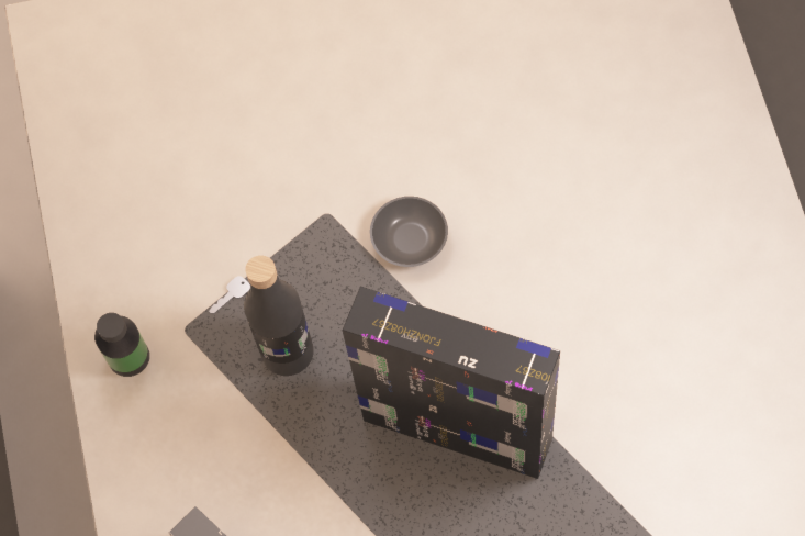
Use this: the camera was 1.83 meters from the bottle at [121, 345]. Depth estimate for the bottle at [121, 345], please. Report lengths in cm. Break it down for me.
Distance ≈ 183.0 cm (your figure)
So the depth is 183.0 cm.
